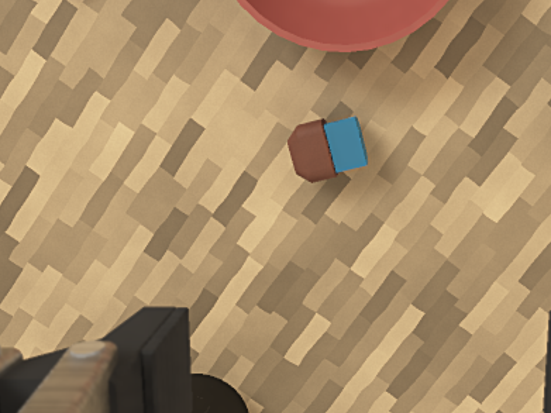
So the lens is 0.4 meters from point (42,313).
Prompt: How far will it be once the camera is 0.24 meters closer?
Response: 0.16 meters

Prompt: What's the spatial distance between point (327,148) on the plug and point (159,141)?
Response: ~0.097 meters

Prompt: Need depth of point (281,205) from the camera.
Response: ~0.359 meters

